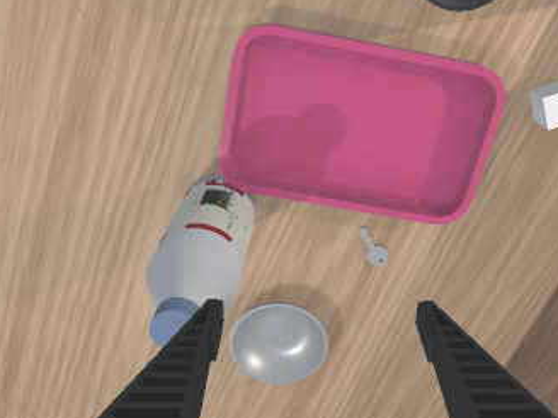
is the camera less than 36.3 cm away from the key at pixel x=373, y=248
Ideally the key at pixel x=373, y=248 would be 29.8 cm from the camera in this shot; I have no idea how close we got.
No.
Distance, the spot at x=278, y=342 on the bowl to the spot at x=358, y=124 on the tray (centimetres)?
23.7
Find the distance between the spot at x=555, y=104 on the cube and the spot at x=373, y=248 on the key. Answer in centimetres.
19.7
